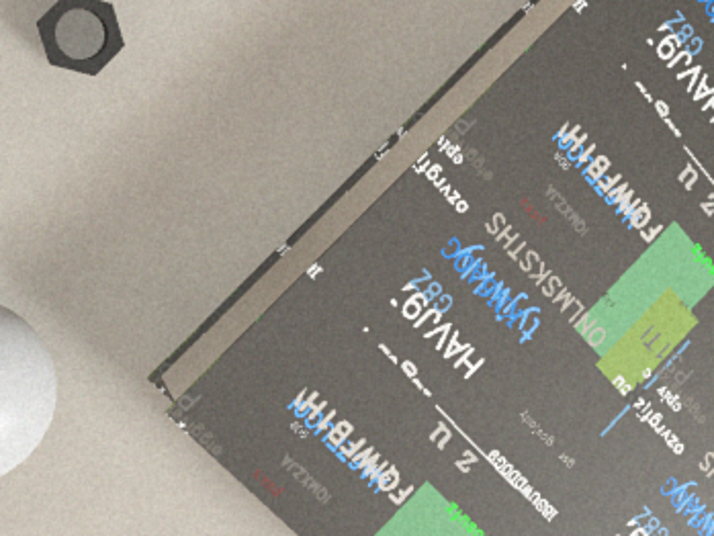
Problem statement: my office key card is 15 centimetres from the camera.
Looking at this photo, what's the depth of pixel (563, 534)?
24.7 centimetres
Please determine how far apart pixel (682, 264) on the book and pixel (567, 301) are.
2.5 centimetres
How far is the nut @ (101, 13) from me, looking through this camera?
22.4 centimetres
